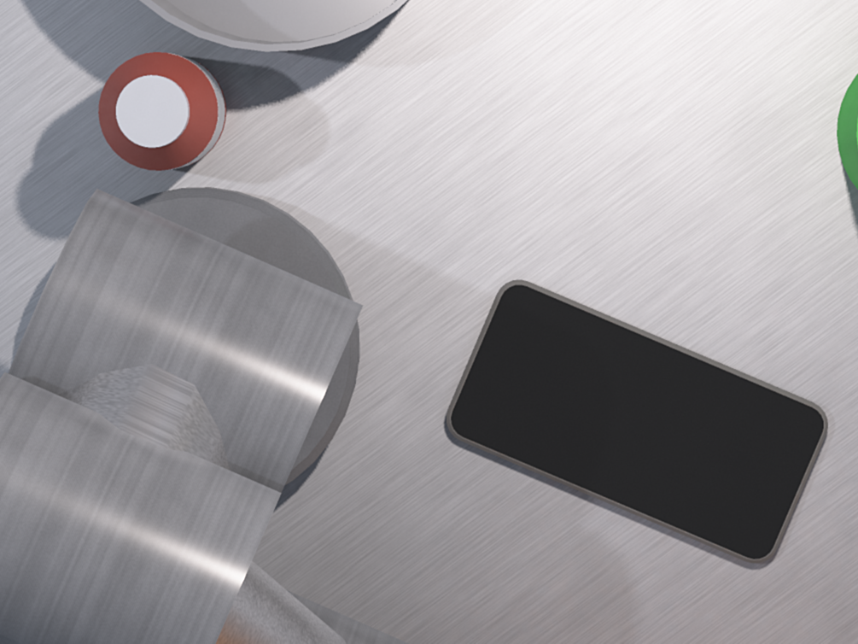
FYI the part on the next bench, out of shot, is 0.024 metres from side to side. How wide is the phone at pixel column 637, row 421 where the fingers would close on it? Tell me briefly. The phone at pixel column 637, row 421: about 0.08 metres.
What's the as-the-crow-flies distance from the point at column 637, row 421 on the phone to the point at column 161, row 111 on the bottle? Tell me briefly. About 0.27 metres.
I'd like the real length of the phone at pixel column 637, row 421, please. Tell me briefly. Maybe 0.16 metres.
